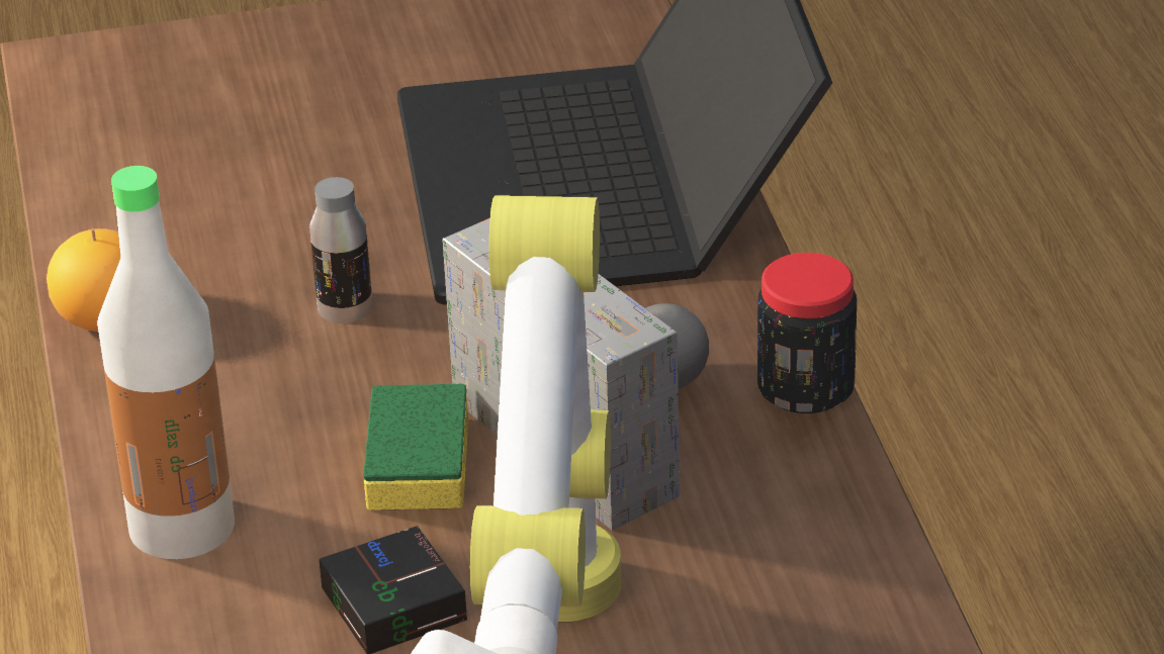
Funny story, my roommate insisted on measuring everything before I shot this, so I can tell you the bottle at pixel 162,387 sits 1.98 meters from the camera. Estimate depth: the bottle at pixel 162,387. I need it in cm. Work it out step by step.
Distance ≈ 198.0 cm (your figure)
There's nothing to calculate: the depth is 198.0 cm.
